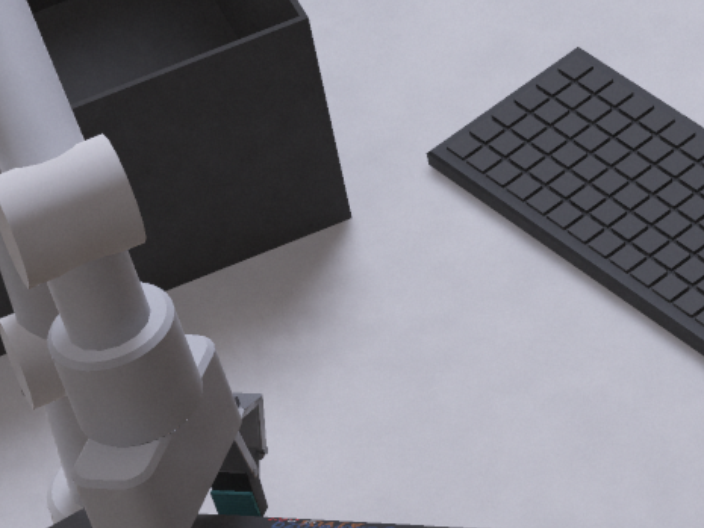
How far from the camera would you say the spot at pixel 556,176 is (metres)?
Roughly 2.58 m
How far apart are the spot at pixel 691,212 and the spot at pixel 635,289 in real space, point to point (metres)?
Roughly 0.07 m
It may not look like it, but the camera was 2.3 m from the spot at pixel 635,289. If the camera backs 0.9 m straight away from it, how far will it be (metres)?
3.2 m
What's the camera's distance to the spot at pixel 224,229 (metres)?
Roughly 2.36 m
